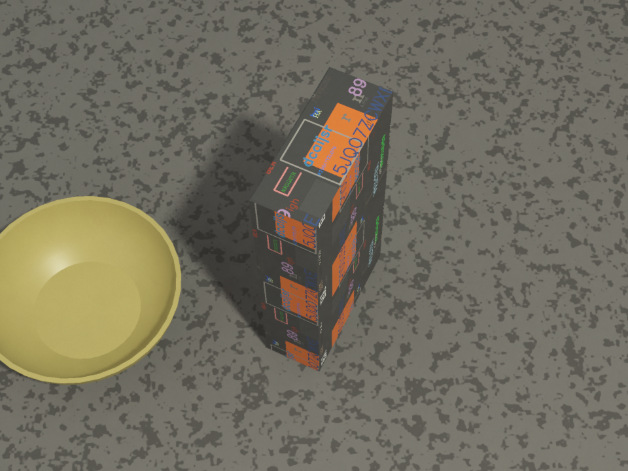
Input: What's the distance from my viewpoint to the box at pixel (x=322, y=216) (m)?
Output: 0.55 m or so.
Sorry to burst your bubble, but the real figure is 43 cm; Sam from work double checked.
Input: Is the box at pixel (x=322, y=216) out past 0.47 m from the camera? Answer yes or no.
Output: No
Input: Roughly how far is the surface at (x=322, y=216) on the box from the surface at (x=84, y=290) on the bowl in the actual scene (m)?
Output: Straight line: 0.185 m.
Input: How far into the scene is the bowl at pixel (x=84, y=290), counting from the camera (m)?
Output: Depth: 0.57 m.
